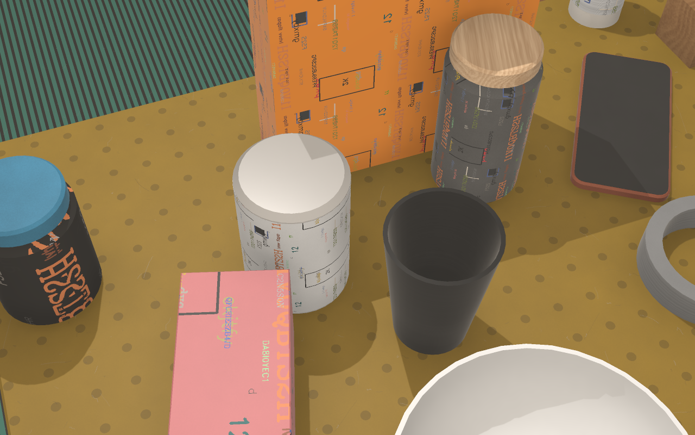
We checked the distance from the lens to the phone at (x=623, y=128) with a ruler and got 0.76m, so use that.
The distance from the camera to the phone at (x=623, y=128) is 0.76m.
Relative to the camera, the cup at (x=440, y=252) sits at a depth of 0.631m.
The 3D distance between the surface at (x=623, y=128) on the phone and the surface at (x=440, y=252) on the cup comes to 0.236m.
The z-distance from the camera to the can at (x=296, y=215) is 0.562m.
